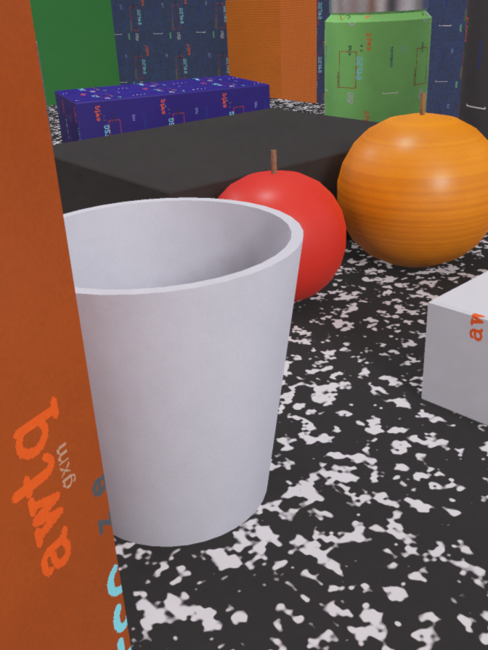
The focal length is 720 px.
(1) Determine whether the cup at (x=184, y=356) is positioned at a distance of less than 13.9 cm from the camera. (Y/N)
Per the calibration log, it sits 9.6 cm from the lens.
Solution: Y
